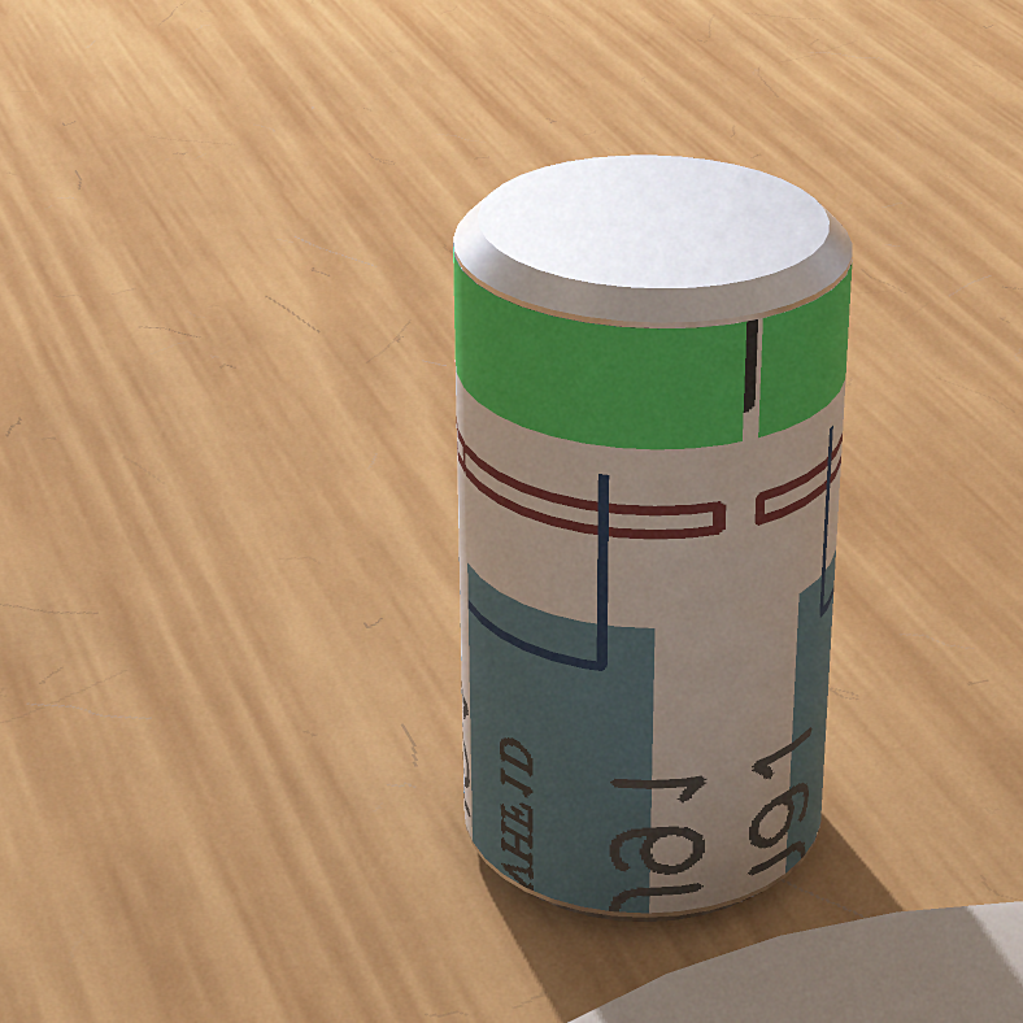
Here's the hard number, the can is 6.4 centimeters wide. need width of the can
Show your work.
True size: about 6.4 cm, as given
There's nothing to calculate: the width is 6.4 cm.
